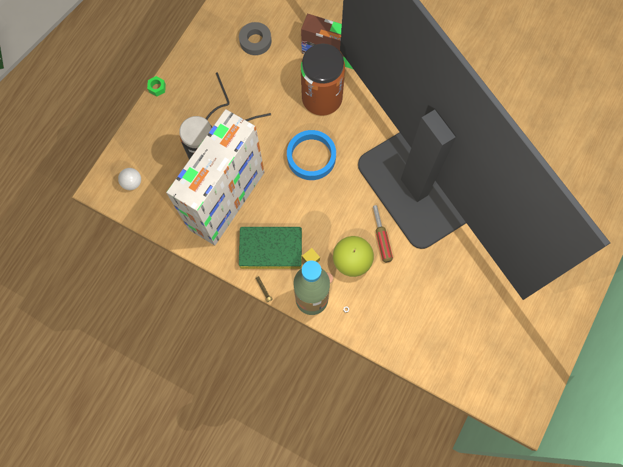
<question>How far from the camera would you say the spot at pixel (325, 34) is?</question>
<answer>about 1.33 m</answer>
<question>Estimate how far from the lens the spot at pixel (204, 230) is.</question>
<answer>about 1.23 m</answer>
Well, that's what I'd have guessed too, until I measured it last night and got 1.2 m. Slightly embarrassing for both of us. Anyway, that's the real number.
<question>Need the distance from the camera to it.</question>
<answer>1.2 m</answer>
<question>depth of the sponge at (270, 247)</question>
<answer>about 1.26 m</answer>
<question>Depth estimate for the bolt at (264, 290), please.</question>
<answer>about 1.25 m</answer>
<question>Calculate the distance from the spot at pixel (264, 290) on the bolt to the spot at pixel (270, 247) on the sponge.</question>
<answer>about 0.08 m</answer>
